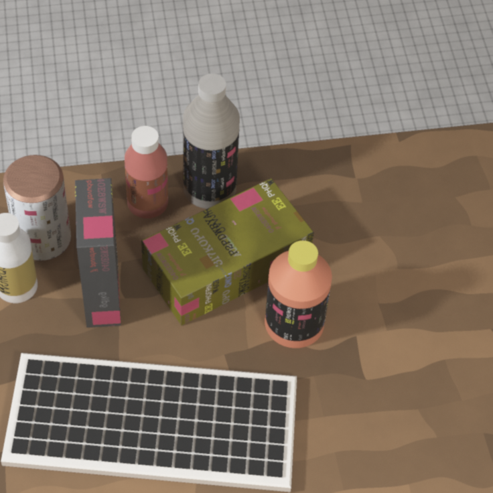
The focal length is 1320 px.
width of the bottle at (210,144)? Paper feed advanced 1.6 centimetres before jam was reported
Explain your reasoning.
Depth ≈ 148.9 cm
Edges: (183, 141), (238, 141)
Size in pixels = 238 - 183 = 55 px
True size = depth × size in pixels / focal length = 148.9 × 55 / 1320 = 6.2 cm
